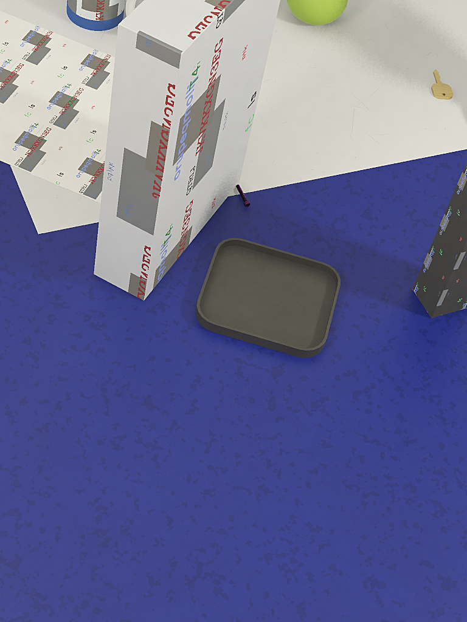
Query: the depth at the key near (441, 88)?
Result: 140.2 centimetres.
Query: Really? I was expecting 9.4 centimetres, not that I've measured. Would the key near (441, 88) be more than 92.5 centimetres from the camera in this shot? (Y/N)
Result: Y.
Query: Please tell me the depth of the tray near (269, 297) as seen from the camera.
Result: 116.4 centimetres.
